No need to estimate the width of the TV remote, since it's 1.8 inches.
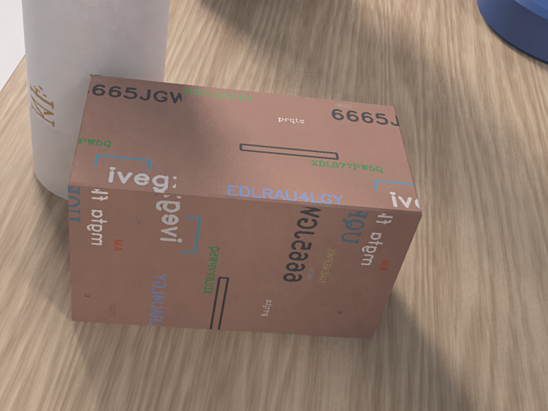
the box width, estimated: 5 inches
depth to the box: 11 inches
